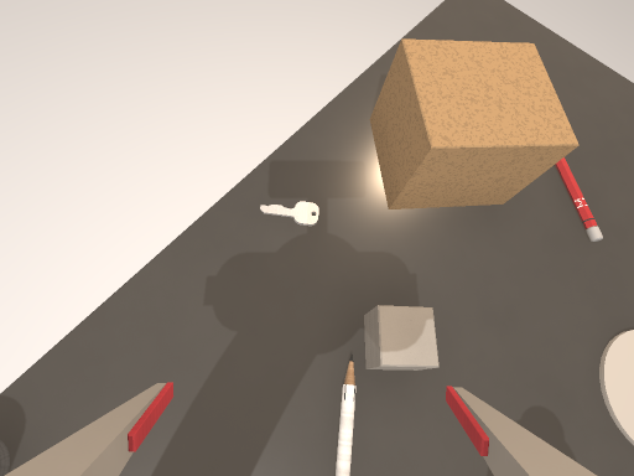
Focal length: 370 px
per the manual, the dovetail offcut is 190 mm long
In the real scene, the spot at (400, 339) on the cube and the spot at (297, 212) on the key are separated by 121 mm, point to point.
